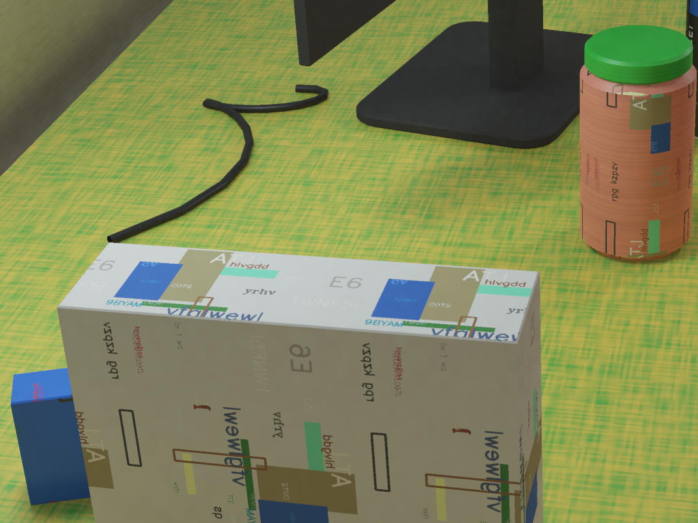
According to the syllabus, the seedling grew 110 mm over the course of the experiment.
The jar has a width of 72 mm.
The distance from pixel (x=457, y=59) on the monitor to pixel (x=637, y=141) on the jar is 373 mm.
